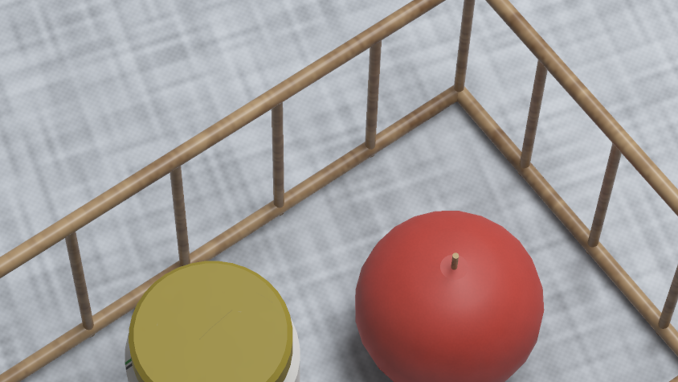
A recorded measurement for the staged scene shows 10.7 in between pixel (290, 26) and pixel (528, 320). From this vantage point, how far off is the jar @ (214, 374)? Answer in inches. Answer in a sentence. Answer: The scene depth at the jar @ (214, 374) is 44.8 in.
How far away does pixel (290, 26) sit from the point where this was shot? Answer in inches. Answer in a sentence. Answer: The range from the camera to pixel (290, 26) is 55 in.
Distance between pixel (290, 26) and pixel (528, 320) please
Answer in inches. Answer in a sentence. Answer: The straight-line distance between pixel (290, 26) and pixel (528, 320) is 10.7 in.
